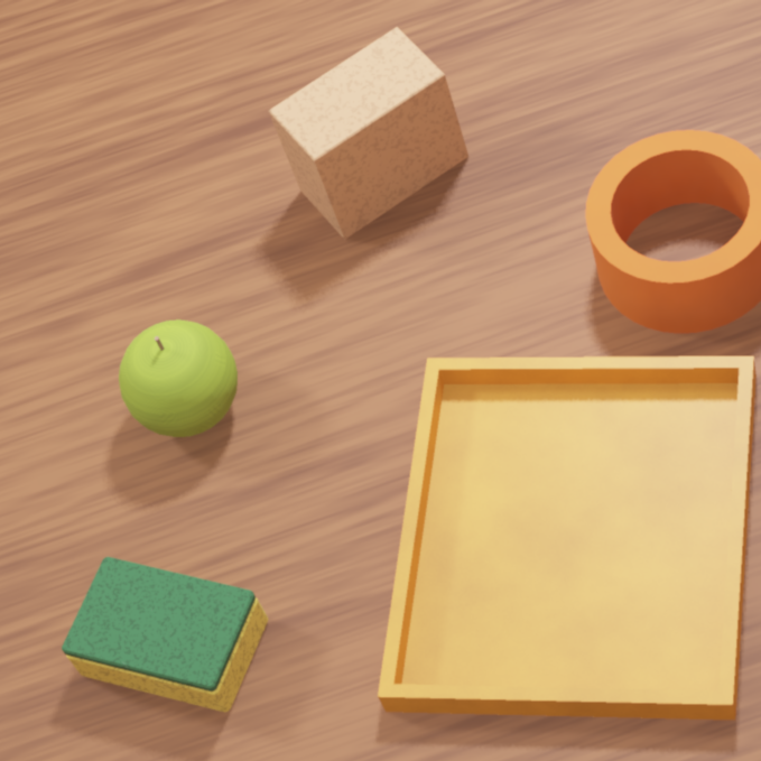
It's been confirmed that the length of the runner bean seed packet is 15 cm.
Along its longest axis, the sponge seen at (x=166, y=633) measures 9 cm.
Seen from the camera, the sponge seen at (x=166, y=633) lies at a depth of 115 cm.
